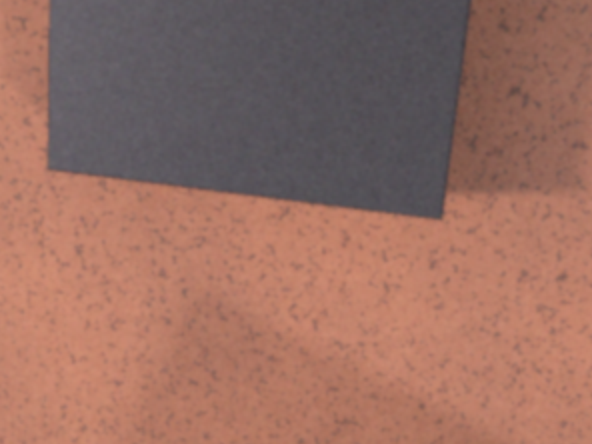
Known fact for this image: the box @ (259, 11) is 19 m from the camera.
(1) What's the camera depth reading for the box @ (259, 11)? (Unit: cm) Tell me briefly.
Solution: Roughly 18.9 centimetres. The 19 m figure must have the wrong number or unit.
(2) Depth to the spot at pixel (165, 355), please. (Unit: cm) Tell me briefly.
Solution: Looks like 24.2 centimetres.
